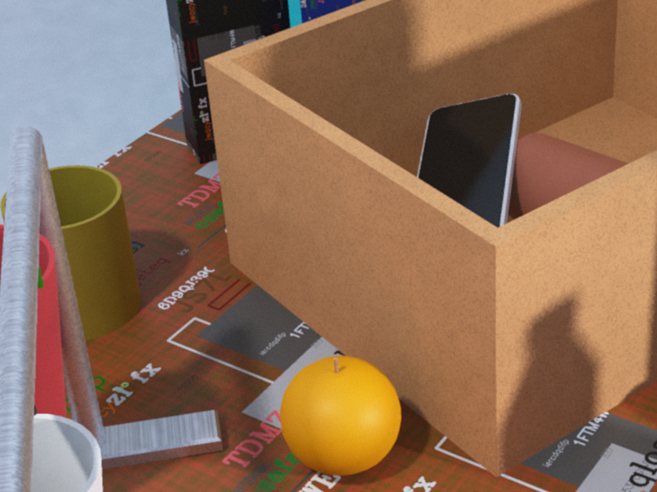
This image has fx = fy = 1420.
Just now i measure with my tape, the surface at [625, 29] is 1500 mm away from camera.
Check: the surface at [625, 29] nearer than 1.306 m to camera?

No.

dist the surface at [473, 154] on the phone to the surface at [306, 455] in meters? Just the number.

0.367

